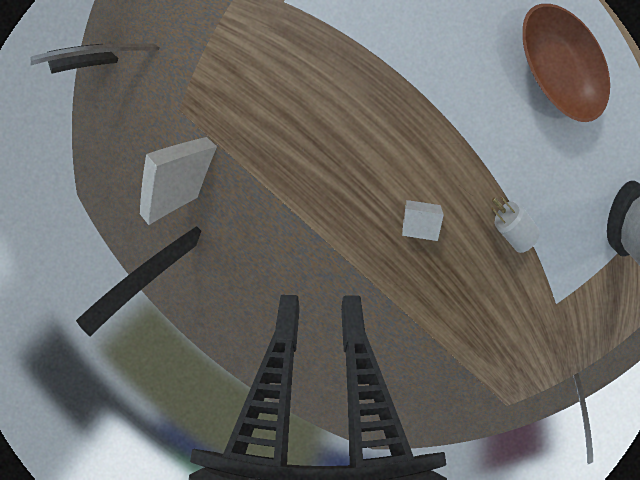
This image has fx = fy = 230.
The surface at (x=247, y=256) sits 1652 millimetres from the camera.
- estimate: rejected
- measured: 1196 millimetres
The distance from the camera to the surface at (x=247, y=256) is 1196 millimetres.
